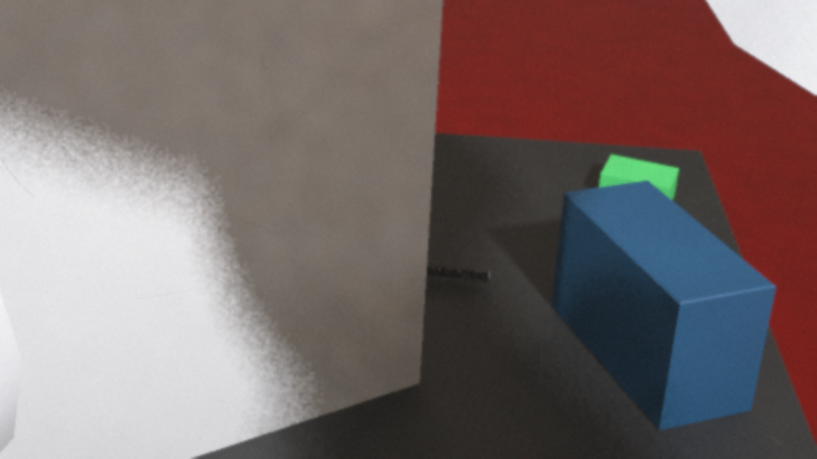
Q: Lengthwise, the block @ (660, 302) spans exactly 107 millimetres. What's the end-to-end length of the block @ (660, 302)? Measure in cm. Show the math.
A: Physical span = 10.7 cm (given)
There's nothing to calculate: the length is 10.7 cm.
